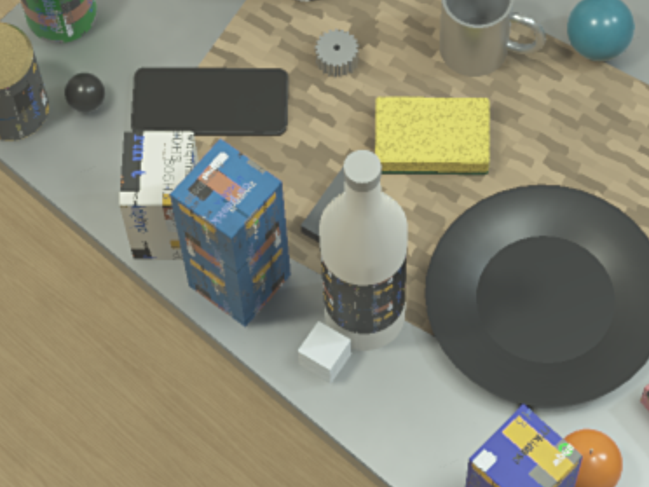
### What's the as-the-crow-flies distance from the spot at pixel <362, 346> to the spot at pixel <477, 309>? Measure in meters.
0.12 metres.

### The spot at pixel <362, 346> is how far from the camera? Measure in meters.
1.9 metres.

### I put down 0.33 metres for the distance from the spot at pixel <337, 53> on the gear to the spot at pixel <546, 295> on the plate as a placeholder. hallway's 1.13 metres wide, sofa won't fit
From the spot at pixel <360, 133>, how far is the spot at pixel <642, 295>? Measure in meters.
0.32 metres.

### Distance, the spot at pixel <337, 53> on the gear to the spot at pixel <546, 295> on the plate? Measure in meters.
0.32 metres.

